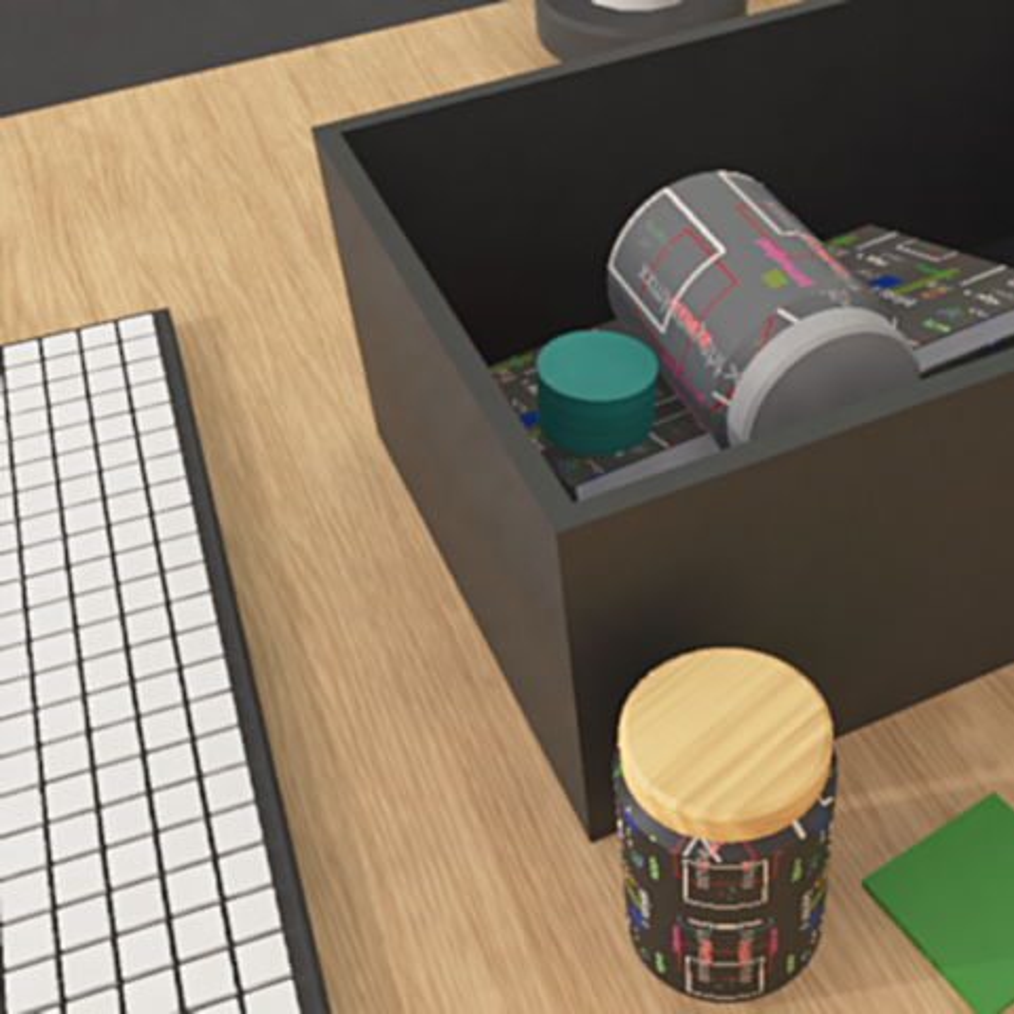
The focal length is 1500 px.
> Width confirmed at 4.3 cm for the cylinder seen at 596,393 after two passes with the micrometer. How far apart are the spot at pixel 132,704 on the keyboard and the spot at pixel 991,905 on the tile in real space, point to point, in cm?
34.9 cm
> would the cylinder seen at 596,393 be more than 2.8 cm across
yes
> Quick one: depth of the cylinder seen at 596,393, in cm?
54.8 cm
